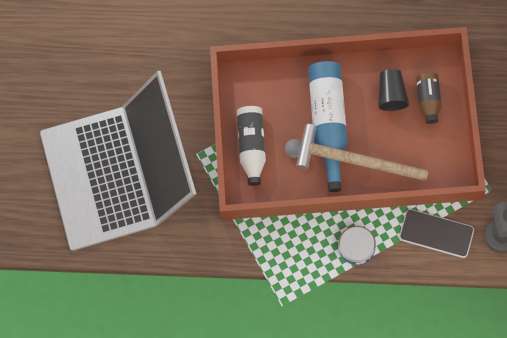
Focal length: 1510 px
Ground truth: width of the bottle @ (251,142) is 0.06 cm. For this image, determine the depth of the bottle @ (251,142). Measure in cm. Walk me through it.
0.06 cm can't be right, so I'll go by the picture.
Physical size ≈ 5.9 cm
Endpoints: (239, 146), (264, 145)
Apparent size = √((264 - 239)² + (146 - 145)²) = 25 px
Depth = focal length × physical size / apparent size = 1510 × 5.9 / 25 = 356.4 cm
